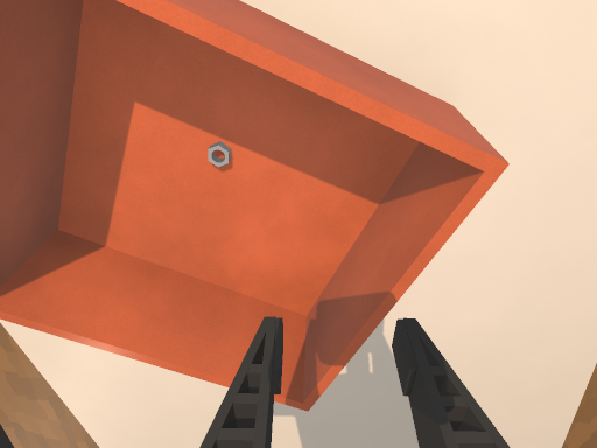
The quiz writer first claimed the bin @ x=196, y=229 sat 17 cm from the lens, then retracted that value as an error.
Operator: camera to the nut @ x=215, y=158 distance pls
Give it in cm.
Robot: 18.5 cm
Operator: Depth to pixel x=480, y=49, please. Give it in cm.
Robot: 15.9 cm
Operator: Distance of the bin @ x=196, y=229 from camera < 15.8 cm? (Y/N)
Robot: N
